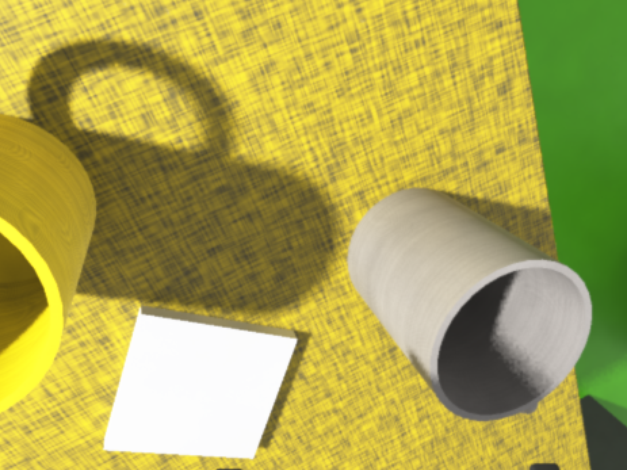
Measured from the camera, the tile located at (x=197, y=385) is 27 centimetres away.
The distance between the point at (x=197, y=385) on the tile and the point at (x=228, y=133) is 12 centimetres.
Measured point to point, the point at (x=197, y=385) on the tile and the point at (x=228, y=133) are 12 centimetres apart.
